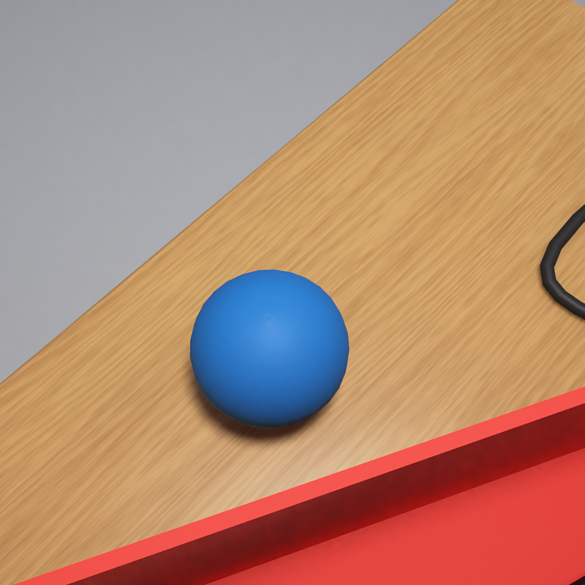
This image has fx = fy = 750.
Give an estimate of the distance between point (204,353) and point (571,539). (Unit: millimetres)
A string stretched from point (204,353) to point (571,539) would measure 171 mm.
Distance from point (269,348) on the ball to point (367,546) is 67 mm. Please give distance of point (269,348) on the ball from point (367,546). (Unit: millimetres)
The direct distance between point (269,348) on the ball and point (367,546) works out to 67 mm.
